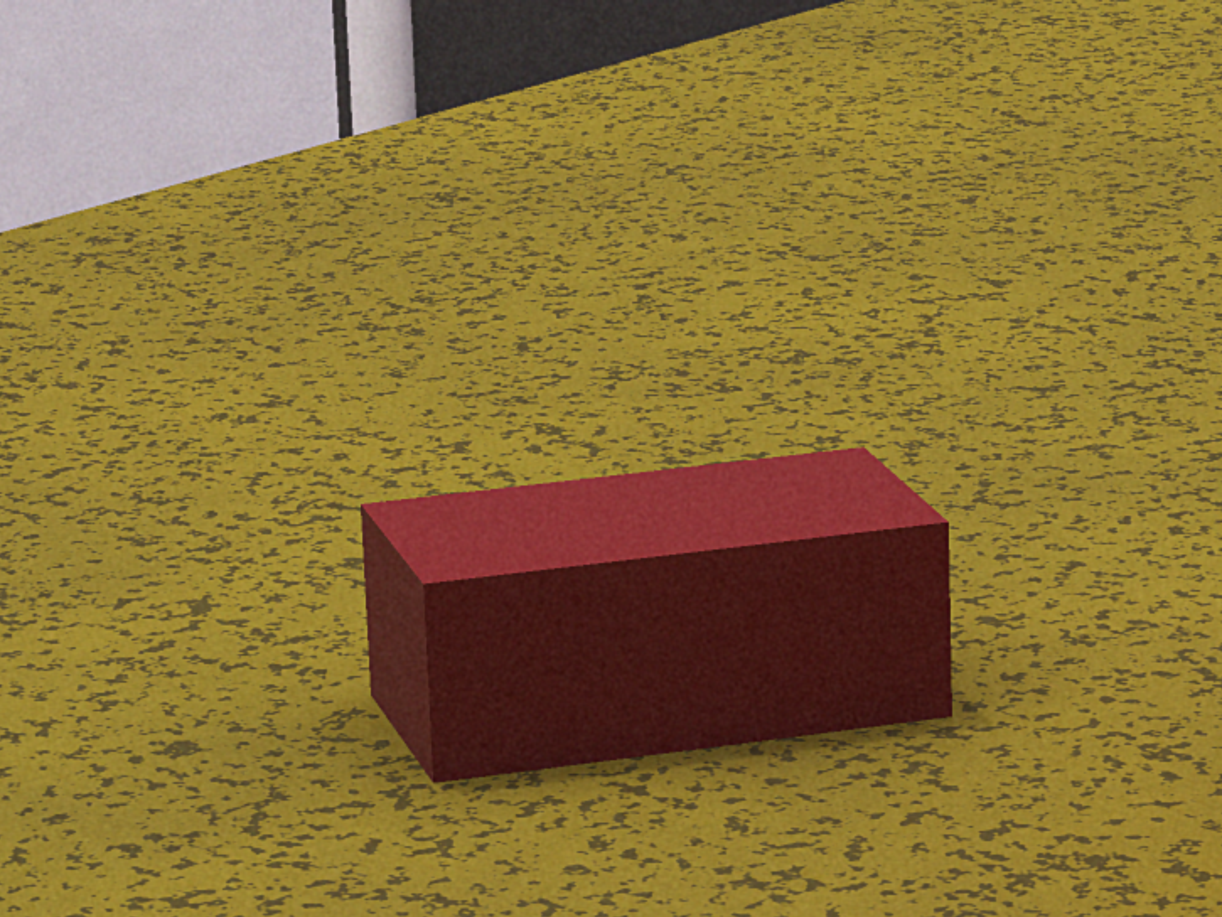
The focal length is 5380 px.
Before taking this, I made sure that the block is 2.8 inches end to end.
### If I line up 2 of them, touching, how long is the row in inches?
5.6 inches

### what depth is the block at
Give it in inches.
24.8 inches

